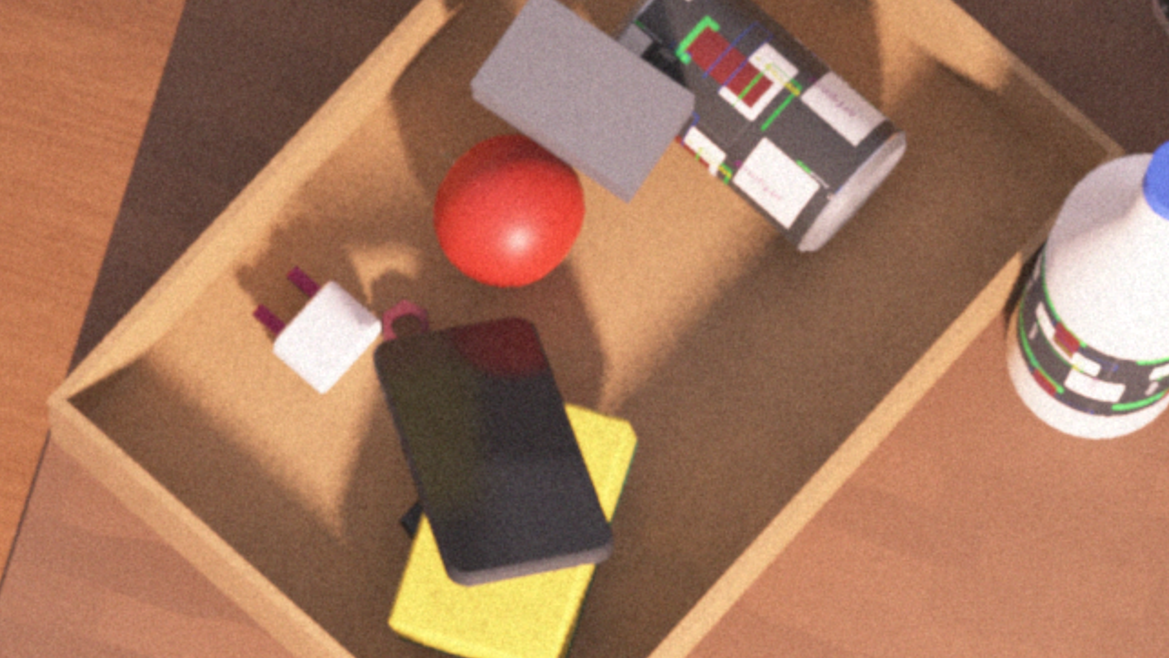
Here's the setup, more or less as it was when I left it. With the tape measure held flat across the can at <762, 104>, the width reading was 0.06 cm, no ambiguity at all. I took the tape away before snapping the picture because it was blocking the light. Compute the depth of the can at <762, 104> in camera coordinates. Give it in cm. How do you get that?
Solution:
0.06 cm can't be right, so I'll go by the picture.
True size: about 6.5 cm
Edges: (699, 160), (801, 43)
Apparent size = sqrt((801 - 699)^2 + (160 - 43)^2) = 155 px
Focal length: about 7370 px
Depth = focal length * true size / apparent size = 7370 * 6.5 / 155 = 309.1 cm
